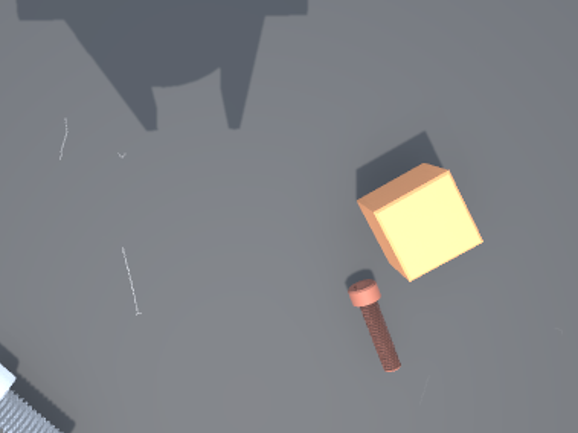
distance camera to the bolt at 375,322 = 350 mm
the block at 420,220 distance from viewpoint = 315 mm
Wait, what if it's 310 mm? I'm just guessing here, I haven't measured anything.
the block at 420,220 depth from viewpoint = 315 mm
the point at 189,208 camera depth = 340 mm
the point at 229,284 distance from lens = 349 mm
